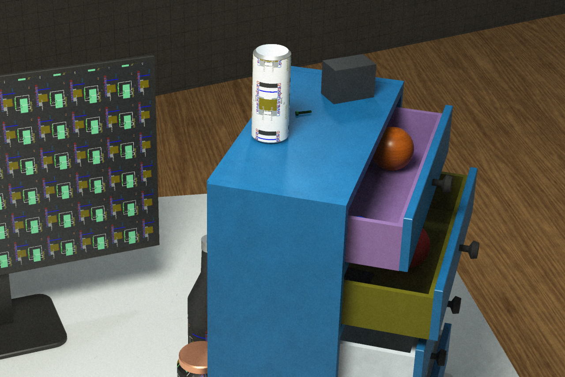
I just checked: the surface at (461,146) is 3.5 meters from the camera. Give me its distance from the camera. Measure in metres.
3.5

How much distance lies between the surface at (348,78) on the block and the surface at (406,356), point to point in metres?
0.36

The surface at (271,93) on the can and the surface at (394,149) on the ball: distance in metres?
0.21

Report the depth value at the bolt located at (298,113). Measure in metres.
1.45

